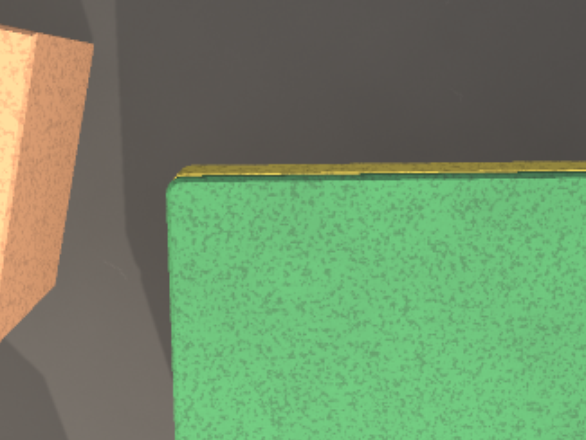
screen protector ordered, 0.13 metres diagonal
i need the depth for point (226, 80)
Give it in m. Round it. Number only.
0.23
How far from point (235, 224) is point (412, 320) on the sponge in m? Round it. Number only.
0.05
